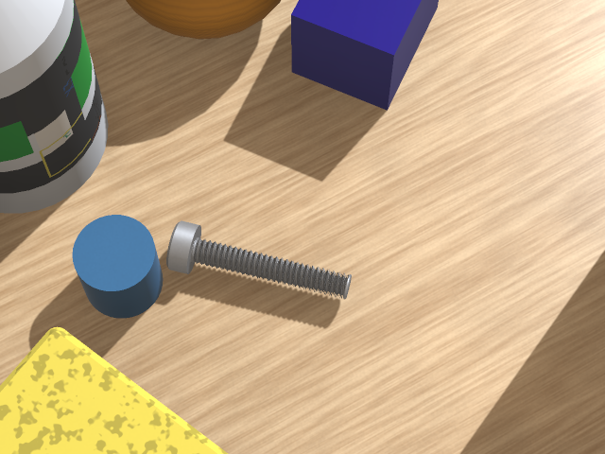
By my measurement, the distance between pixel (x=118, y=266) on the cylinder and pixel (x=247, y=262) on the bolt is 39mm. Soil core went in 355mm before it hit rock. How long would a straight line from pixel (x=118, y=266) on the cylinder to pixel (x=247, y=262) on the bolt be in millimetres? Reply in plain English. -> 39mm, as you mentioned.
